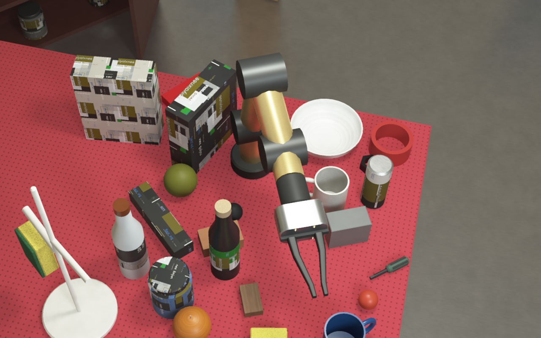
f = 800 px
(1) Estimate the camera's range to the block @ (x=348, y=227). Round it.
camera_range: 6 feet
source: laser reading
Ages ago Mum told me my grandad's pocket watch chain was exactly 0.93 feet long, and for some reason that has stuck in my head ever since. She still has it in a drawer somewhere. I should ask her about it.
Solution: Based on your figure, 6 feet.
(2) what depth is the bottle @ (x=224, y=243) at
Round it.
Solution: It's 6 feet away.
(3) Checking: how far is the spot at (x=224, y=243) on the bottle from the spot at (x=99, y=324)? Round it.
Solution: It comes to 1 foot.
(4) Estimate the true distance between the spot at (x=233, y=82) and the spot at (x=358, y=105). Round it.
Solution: 4 feet
